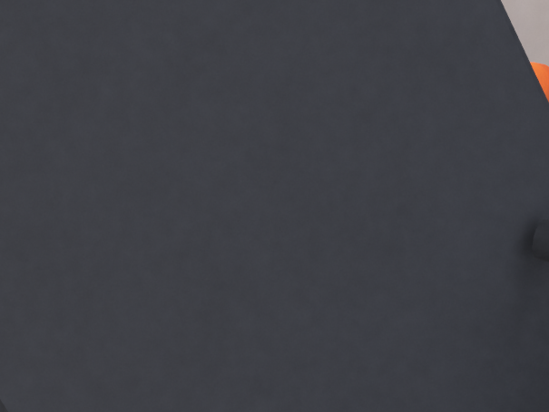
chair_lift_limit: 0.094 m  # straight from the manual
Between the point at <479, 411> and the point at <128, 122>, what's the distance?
0.33 m
